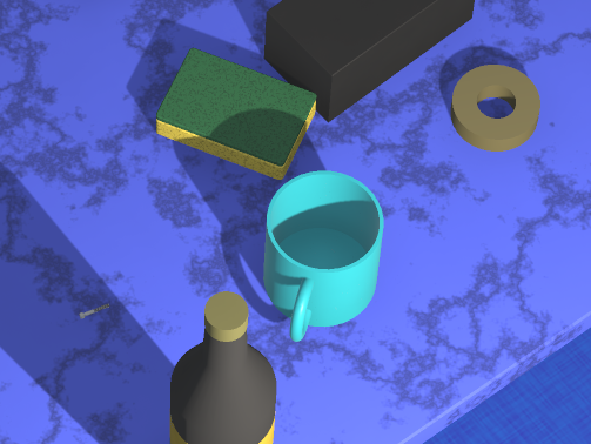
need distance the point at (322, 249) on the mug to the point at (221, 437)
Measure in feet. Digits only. 1
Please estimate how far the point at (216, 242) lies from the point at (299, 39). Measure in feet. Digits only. 0.6
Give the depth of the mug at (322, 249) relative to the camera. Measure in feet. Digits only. 8.3
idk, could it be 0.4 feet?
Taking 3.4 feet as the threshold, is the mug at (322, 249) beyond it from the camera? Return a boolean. true
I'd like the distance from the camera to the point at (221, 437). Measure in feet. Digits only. 7.4
